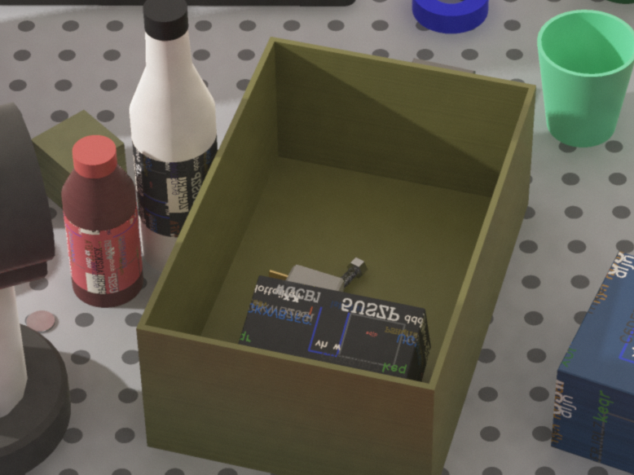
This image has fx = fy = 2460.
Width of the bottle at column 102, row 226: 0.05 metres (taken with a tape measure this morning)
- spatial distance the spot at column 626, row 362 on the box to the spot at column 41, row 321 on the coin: 0.42 metres
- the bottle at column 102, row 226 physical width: 0.05 metres
